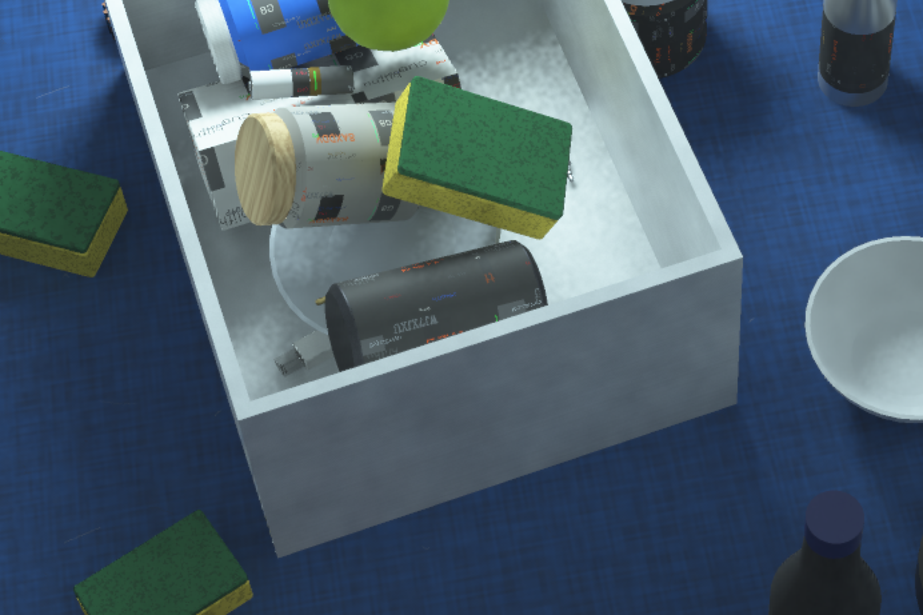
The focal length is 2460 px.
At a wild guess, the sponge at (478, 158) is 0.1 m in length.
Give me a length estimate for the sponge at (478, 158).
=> 0.11 m
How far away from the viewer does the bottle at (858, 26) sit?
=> 1.62 m
